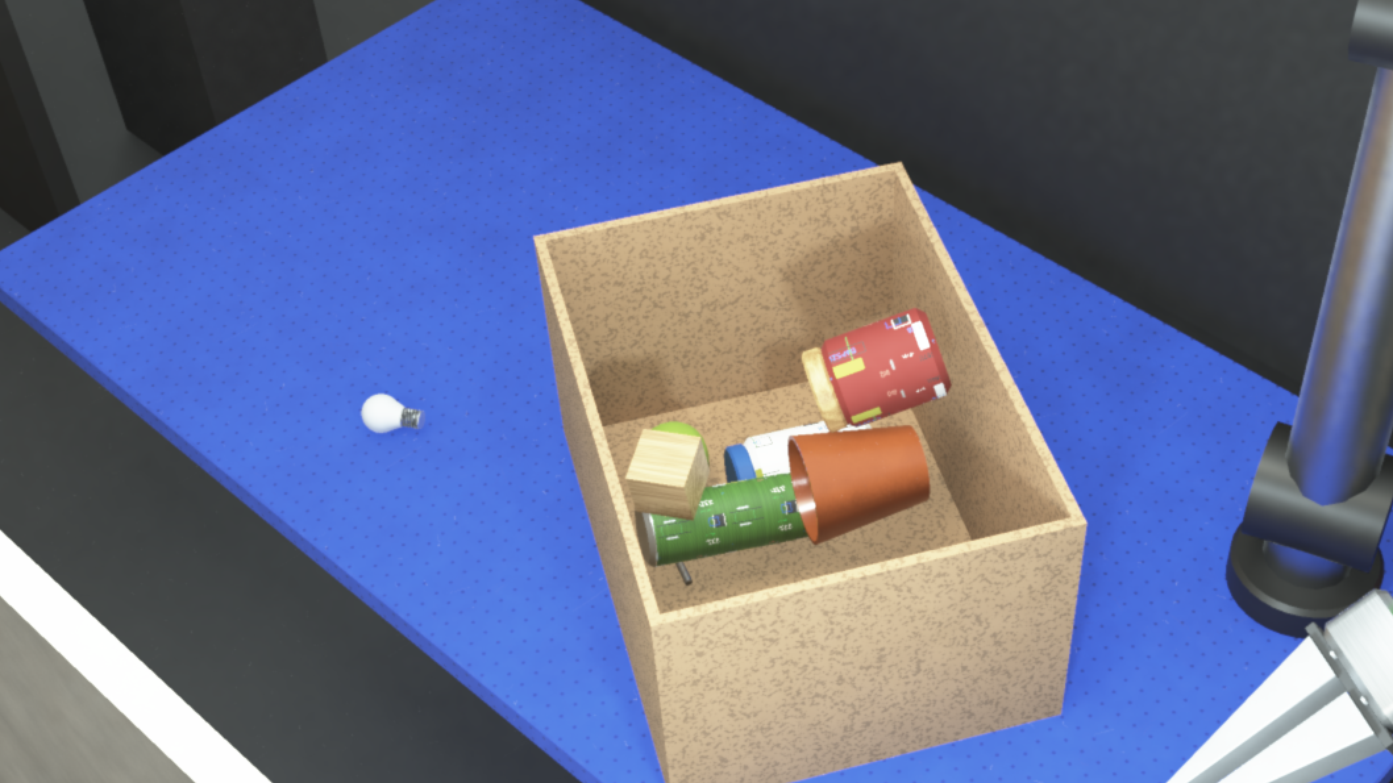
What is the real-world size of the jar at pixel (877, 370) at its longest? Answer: 0.09 m
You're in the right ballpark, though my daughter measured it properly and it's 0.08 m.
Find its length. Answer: 0.08 m
